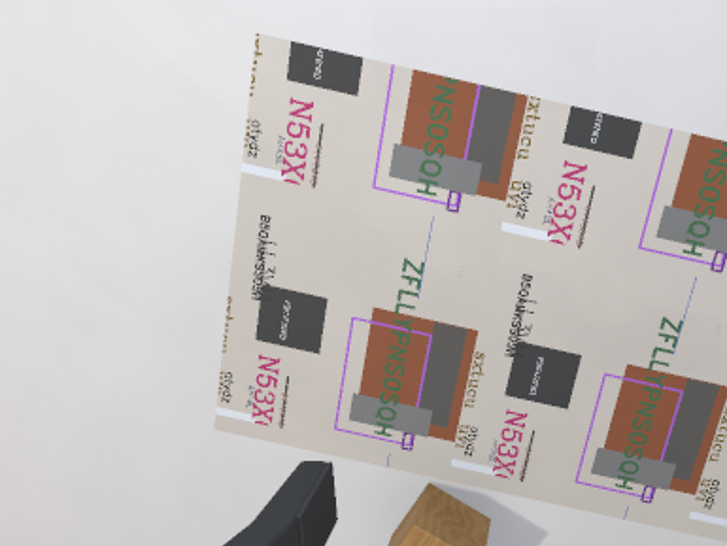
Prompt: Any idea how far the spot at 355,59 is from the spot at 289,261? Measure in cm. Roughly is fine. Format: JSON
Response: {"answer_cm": 11}

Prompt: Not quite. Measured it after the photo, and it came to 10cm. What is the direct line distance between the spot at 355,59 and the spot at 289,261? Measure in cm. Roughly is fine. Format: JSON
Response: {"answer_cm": 10}

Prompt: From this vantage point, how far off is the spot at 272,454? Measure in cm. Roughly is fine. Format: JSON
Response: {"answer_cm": 38}

